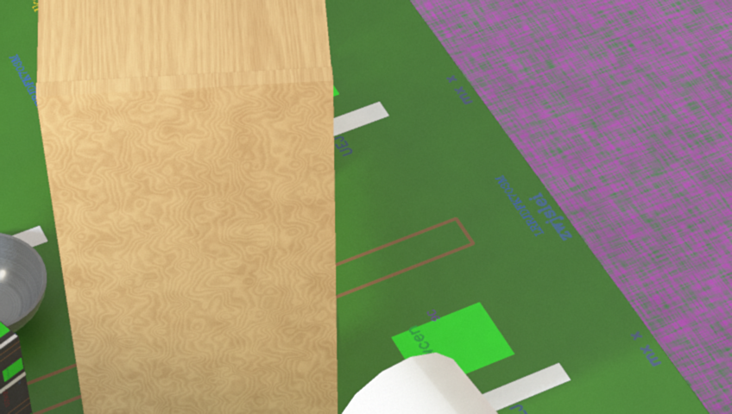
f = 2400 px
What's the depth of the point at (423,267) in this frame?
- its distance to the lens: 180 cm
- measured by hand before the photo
180 cm
